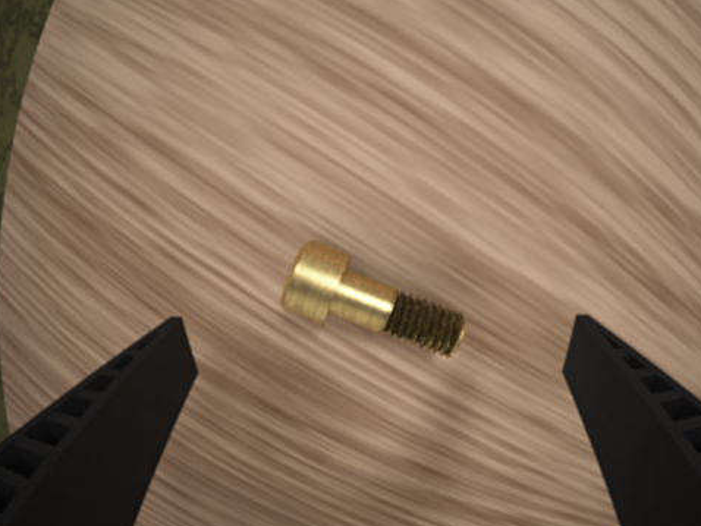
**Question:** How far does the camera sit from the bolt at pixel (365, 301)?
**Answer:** 5 in

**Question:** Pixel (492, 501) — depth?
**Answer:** 7.1 in

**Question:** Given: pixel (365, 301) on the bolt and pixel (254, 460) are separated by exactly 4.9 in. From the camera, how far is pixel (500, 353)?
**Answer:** 5.7 in

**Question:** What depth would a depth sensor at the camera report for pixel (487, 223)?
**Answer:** 5.1 in

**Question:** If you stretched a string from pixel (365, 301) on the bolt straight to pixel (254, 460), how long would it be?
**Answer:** 4.9 in

